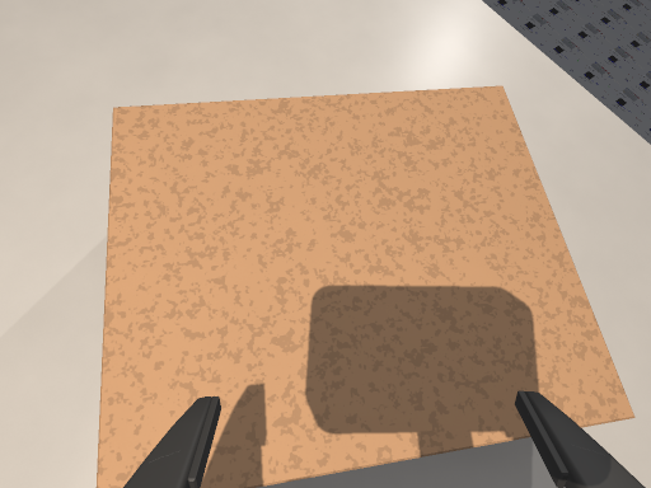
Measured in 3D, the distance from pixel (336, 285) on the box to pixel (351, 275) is 0.8 cm.
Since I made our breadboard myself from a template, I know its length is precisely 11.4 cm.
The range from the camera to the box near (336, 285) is 19 cm.
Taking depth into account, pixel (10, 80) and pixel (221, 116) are 20.7 cm apart.
